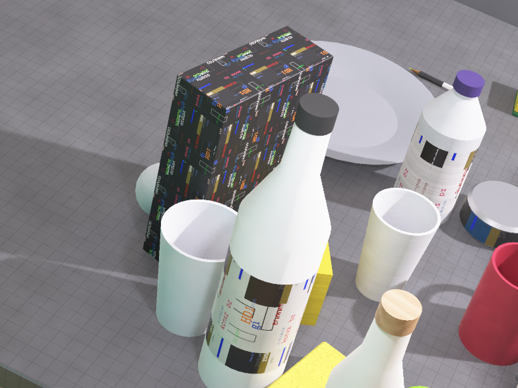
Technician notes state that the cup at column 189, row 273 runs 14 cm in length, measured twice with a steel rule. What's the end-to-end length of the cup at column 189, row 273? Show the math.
Physical size ≈ 14.0 cm, as given
Answer: 14.0 cm
